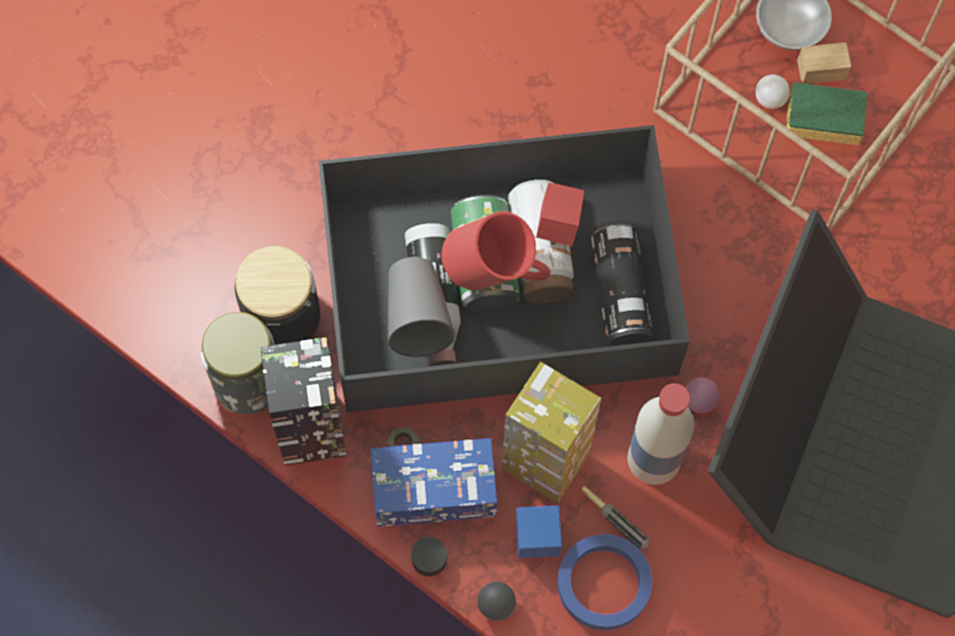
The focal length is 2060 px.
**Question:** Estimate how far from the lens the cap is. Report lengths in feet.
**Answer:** It's roughly 7.4 ft from the lens.

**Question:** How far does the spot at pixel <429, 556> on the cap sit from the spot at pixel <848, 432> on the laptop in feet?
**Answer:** 1.6 ft or so.

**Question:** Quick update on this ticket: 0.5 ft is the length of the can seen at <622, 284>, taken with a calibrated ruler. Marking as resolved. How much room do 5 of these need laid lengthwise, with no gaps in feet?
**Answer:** That would be 2.5 ft.

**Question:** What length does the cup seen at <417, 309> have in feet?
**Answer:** 0.4 ft end to end.

